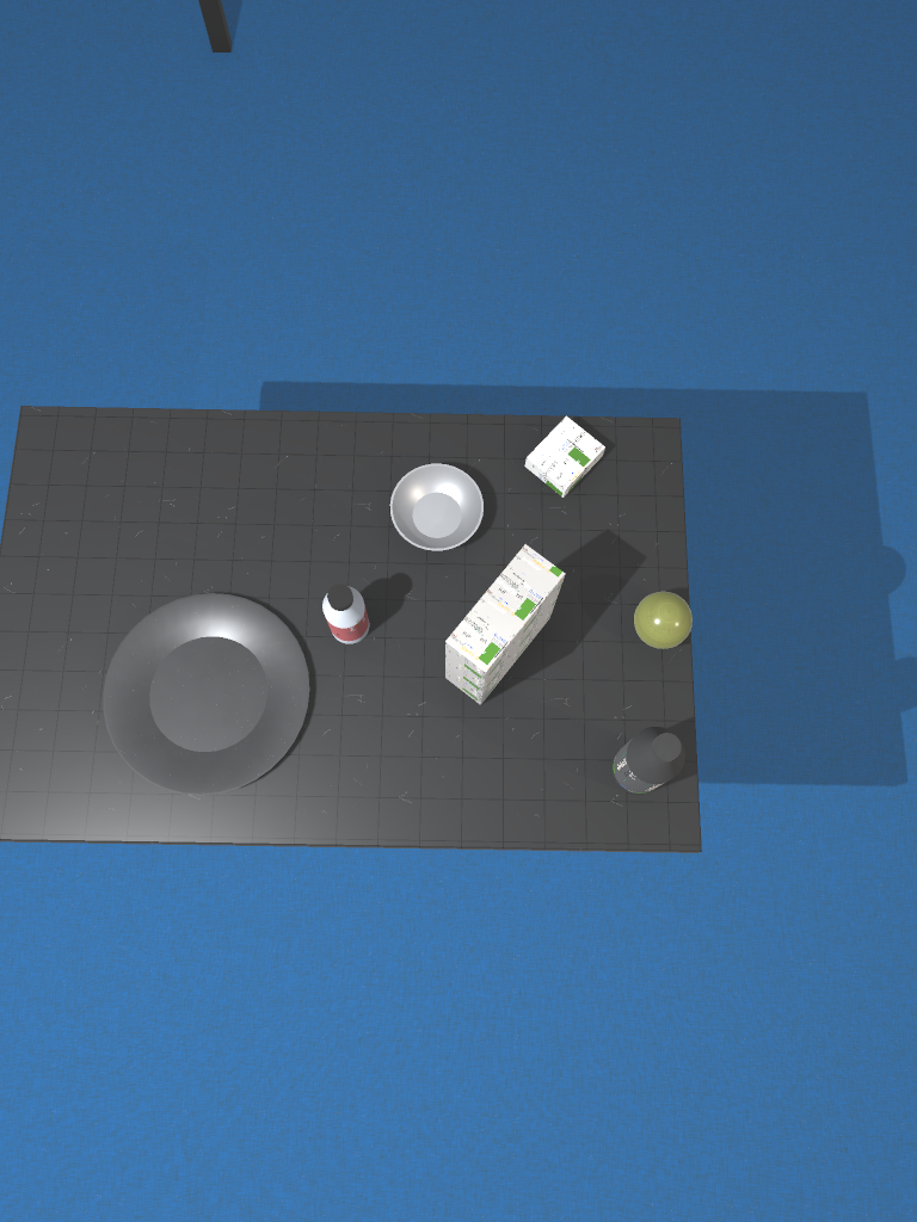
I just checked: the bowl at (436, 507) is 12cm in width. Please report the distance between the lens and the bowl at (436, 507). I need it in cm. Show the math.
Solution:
True size = 12.0 cm, as given
Edges: (405, 538), (468, 475)
Size in pixels = √((468 − 405)² + (538 − 475)²) = 89 px
Focal length ≈ 1030 px
Distance from the camera = focal length × true size ÷ size in pixels = 1030 × 12.0 ÷ 89 = 138.9 cm
